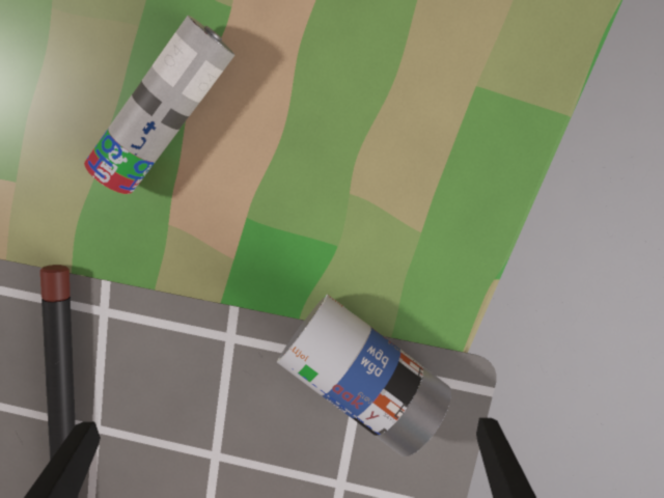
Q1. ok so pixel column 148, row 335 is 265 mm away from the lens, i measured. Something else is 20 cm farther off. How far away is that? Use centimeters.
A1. 46.5 cm

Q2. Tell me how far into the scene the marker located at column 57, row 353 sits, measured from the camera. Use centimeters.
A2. roughly 26 cm

